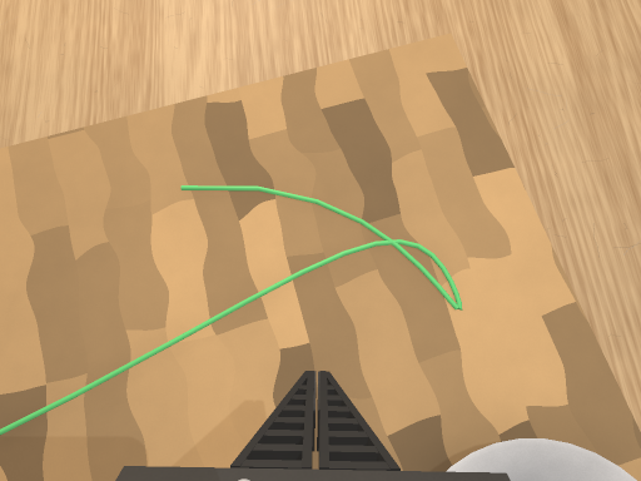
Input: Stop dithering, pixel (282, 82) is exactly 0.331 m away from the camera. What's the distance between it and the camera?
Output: 0.331 m
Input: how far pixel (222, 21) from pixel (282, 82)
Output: 0.076 m
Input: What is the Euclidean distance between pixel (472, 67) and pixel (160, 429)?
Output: 0.336 m
